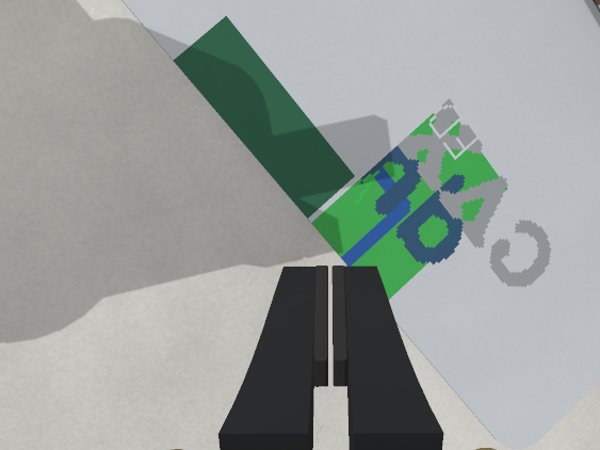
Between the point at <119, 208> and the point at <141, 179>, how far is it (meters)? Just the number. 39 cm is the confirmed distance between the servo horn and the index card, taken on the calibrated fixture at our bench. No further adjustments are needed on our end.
0.007
